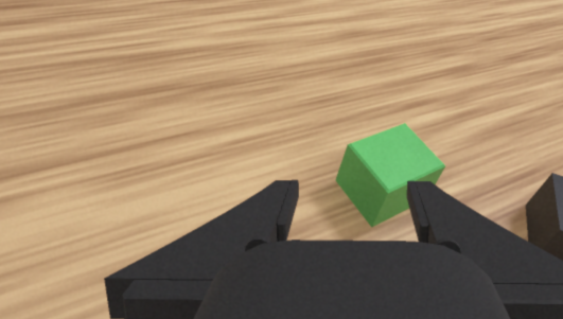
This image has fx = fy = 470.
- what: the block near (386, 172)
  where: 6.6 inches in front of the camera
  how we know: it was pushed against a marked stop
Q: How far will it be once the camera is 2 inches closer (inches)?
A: 4.6 inches.
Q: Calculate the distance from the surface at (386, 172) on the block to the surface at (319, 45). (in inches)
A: 4.3 inches.
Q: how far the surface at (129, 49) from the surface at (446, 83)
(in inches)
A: 6.3 inches.
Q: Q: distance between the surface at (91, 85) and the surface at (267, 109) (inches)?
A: 2.9 inches.
